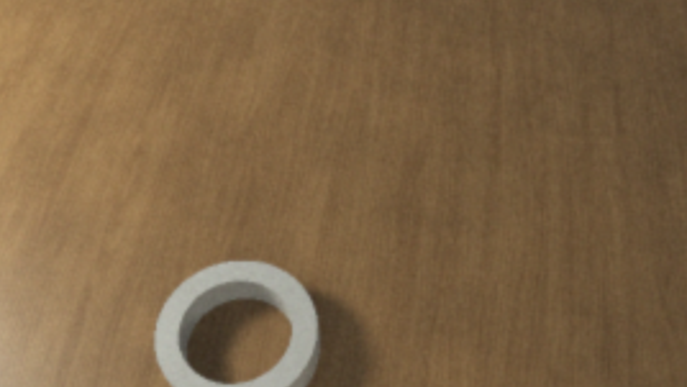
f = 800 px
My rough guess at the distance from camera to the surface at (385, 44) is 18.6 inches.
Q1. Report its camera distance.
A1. 27.4 inches

